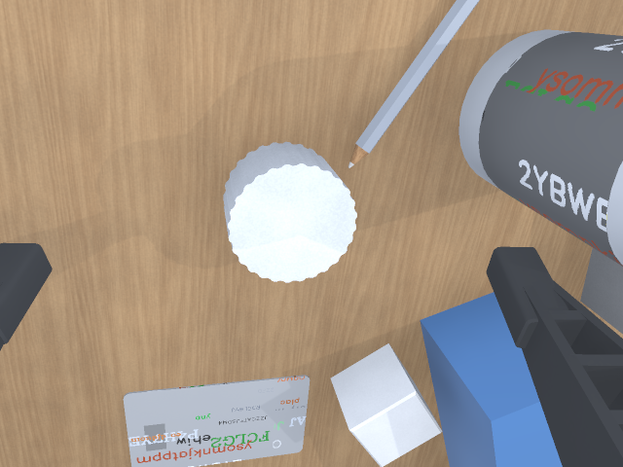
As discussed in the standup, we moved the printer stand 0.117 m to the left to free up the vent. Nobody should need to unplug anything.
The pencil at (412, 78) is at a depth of 0.167 m.
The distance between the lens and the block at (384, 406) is 0.204 m.
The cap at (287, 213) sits 0.158 m from the camera.
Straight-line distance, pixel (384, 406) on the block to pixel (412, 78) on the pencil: 0.136 m.
